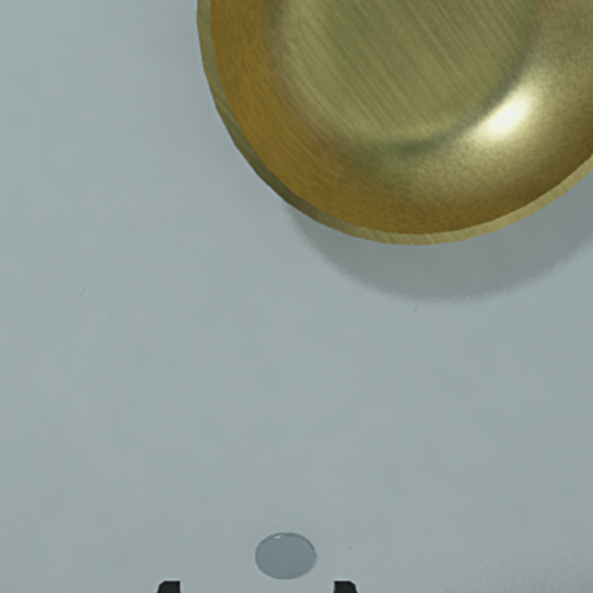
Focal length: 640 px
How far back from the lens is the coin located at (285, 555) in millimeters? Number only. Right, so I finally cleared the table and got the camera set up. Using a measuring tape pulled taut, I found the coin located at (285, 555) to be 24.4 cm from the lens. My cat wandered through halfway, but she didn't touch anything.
244

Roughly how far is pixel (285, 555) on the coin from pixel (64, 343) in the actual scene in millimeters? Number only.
118

